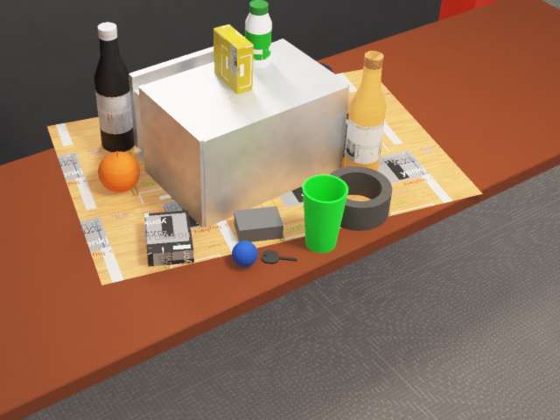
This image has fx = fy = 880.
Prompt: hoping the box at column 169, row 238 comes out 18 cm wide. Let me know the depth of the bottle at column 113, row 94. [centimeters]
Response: Roughly 148 cm.

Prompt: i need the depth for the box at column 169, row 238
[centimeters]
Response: Roughly 134 cm.

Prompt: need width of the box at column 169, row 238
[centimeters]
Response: Roughly 7 cm.

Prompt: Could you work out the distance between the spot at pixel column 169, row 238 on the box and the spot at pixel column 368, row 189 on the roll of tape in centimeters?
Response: Roughly 35 cm.

